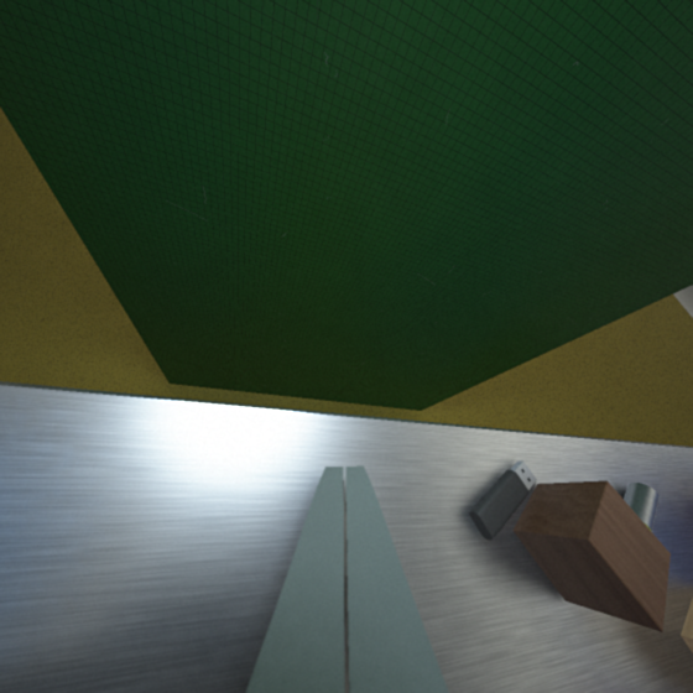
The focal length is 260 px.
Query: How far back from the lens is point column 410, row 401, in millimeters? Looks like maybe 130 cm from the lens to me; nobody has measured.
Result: 1013
